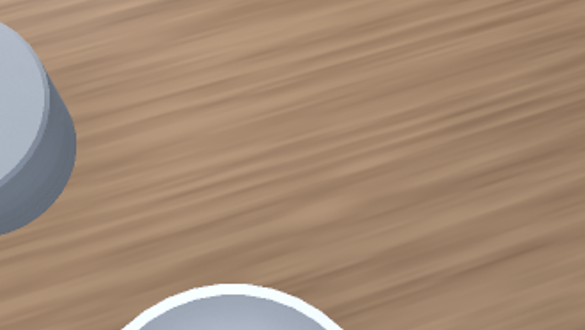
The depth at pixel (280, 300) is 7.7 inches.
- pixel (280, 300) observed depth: 7.7 inches.
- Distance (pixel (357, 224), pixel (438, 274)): 1.2 inches.
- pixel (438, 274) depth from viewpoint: 9.1 inches.
